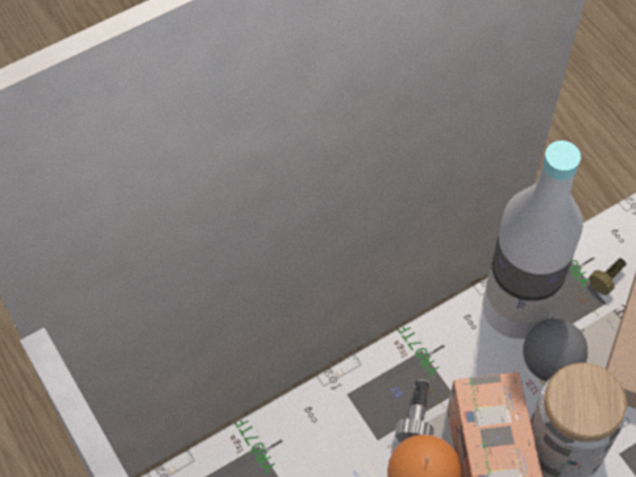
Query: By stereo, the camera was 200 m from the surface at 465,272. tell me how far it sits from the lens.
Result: I think there's been a mix-up: it looks like 203.2 centimeters, not 200 m.
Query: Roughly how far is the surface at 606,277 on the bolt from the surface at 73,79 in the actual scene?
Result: 60.1 centimeters
